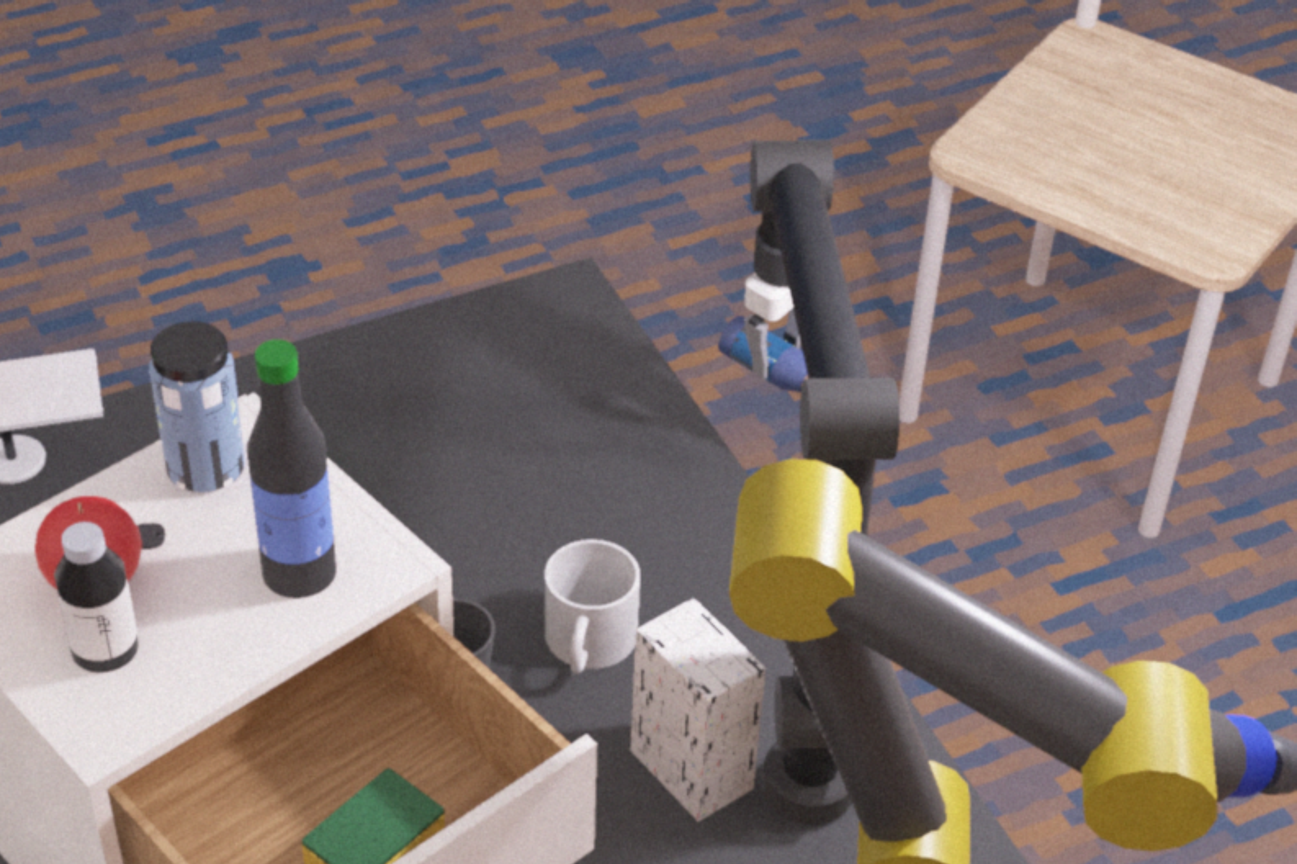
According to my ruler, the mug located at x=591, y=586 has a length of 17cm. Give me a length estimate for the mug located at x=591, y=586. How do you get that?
Actual size = 17.0 cm, as given
Answer: 17.0 cm
